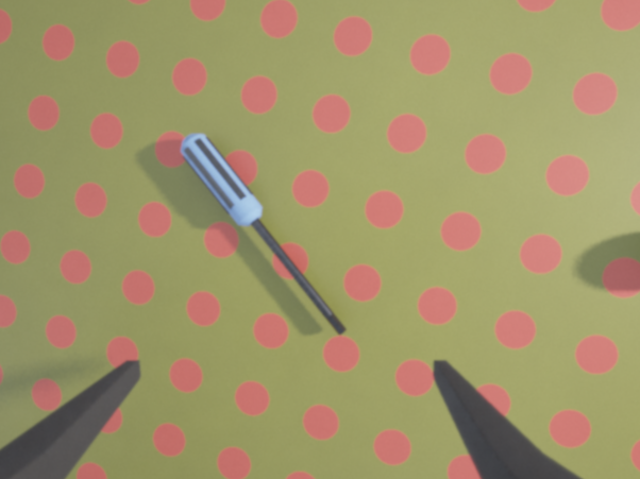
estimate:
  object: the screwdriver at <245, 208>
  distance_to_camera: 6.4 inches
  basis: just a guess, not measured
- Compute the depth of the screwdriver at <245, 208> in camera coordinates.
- around 7.6 inches
